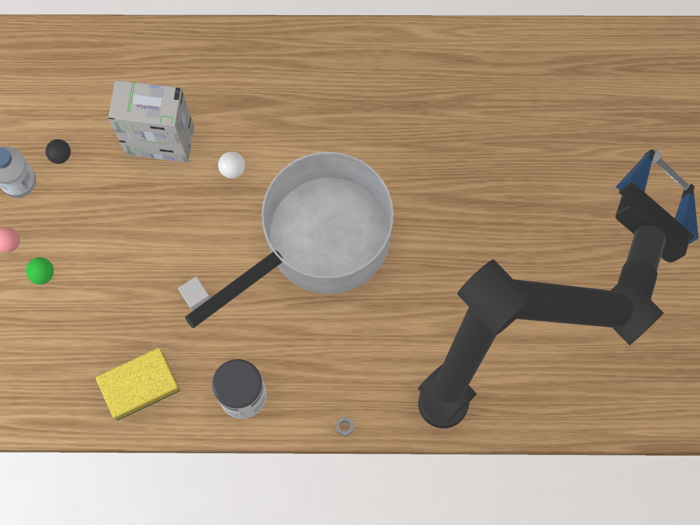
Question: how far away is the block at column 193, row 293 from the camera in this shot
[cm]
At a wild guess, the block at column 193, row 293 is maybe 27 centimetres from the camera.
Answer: 226 centimetres.

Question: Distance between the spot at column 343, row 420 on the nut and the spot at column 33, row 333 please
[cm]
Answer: I get 51 centimetres.

